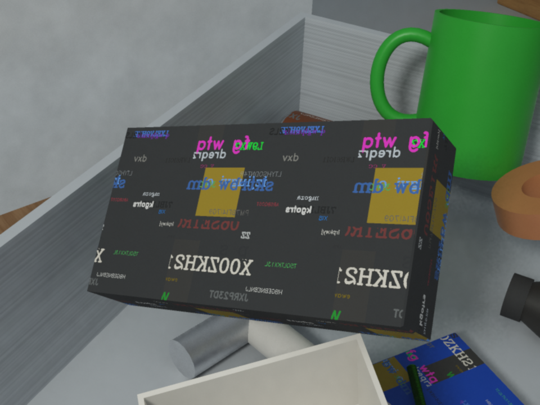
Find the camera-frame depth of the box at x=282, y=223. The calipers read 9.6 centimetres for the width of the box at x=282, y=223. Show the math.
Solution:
Actual span = 9.6 cm, as given
Opposite edges: (259, 321), (283, 122)
Apparent span = √((283 - 259)² + (321 - 122)²) = 200 px
Focal length ≈ 790 px
Distance = focal length · actual span / apparent span = 790 · 9.6 / 200 = 37.9 cm
